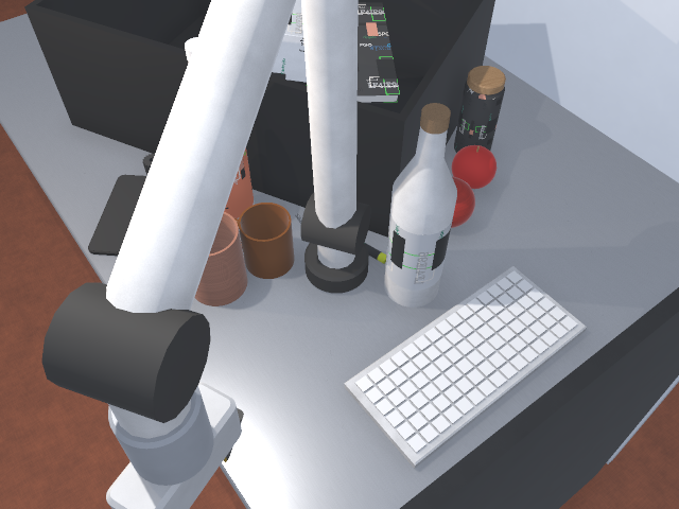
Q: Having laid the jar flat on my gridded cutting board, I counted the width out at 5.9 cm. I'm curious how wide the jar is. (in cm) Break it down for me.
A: True size ≈ 5.9 cm (given)
There's nothing to calculate: the width is 5.9 cm.
